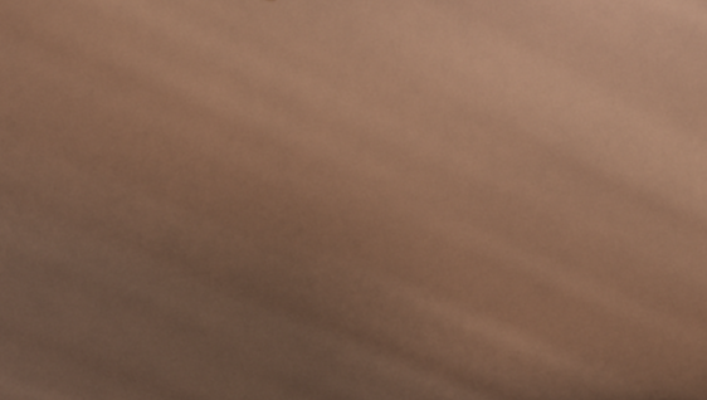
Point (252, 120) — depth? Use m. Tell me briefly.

Point (252, 120) sits 0.075 m from the camera.

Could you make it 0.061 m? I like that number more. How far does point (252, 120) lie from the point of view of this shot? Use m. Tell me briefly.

Point (252, 120) has a depth from the camera of 0.075 m.

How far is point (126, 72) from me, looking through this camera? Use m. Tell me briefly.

Relative to the camera, point (126, 72) sits at a depth of 0.072 m.

